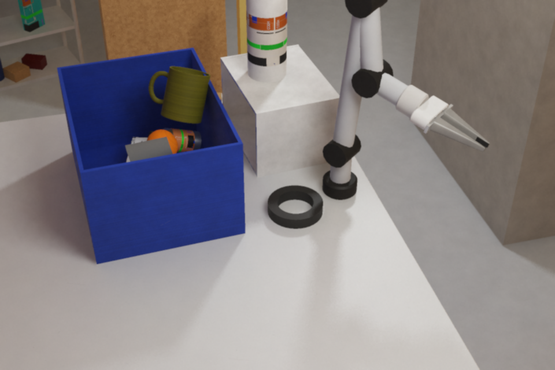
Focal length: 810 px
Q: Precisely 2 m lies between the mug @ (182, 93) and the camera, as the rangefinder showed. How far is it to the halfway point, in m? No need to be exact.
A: That comes to 1 m.
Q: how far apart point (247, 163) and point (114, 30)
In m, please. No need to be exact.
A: 1.8 m
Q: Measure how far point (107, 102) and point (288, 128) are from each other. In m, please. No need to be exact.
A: 0.5 m
